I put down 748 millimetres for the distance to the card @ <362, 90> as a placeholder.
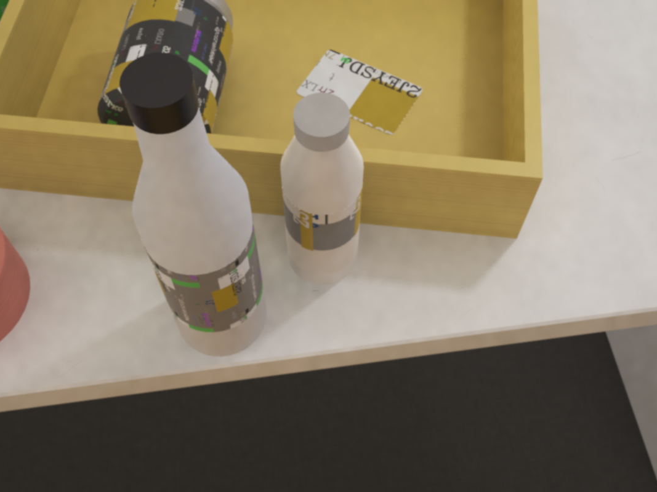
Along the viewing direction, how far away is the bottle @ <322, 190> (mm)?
About 432 millimetres
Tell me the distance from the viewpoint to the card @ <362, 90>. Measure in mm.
About 609 millimetres
